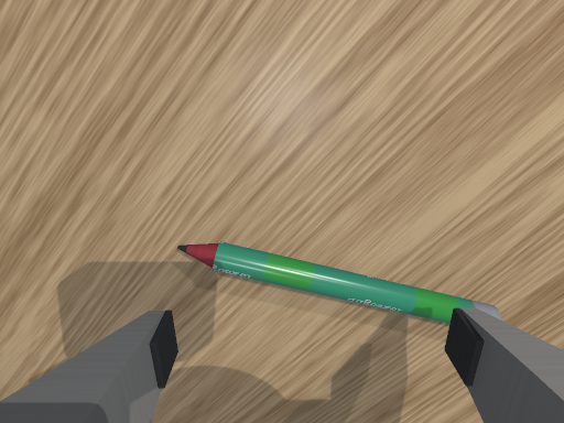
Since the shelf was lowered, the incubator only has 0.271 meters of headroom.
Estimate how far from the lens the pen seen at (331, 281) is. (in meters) approx. 0.119 meters
